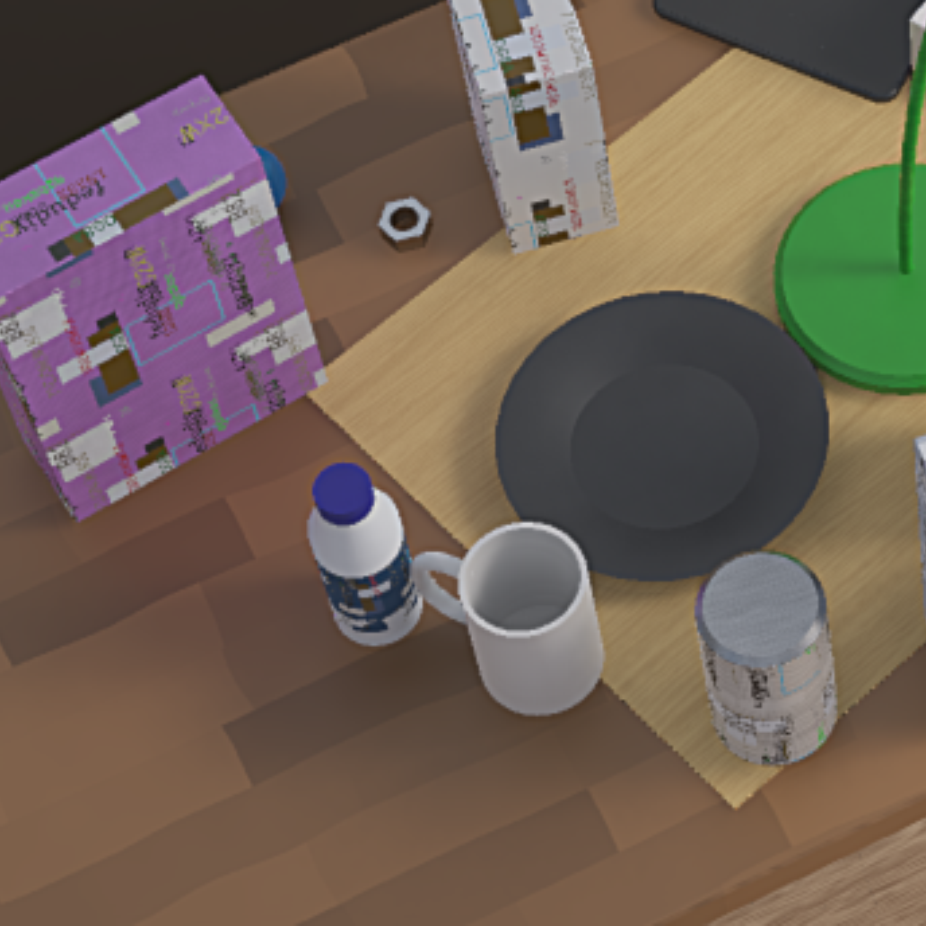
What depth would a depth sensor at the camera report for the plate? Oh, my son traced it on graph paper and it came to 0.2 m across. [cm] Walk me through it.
Physical span ≈ 20.0 cm, as given
Endpoints: (496, 436), (827, 436)
Span in pixels = 827 − 496 = 331 px
Focal length ≈ 4050 px
Distance from the camera = focal length × physical span / span in pixels = 4050 × 20.0 / 331 = 244.7 cm
